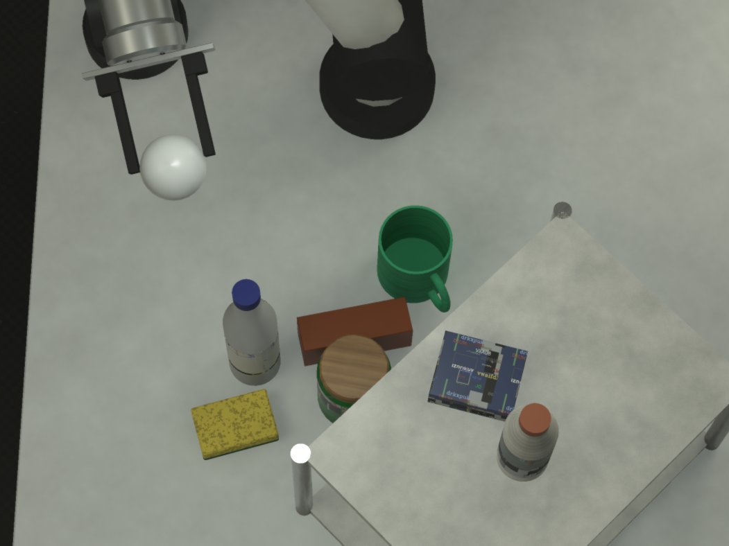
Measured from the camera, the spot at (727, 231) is 228 centimetres away.
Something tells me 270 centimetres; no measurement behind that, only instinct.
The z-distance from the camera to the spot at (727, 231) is 228 centimetres.
